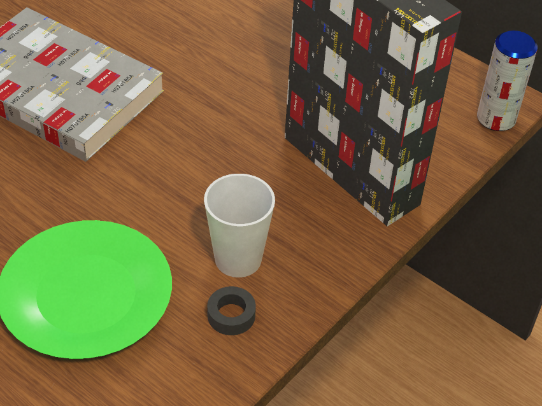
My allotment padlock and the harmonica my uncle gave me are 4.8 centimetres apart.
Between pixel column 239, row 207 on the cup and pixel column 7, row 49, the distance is 44 centimetres.
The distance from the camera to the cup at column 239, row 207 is 122.8 centimetres.
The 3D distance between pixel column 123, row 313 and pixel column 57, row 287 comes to 8.7 centimetres.
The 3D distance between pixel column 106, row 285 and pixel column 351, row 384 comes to 102.1 centimetres.
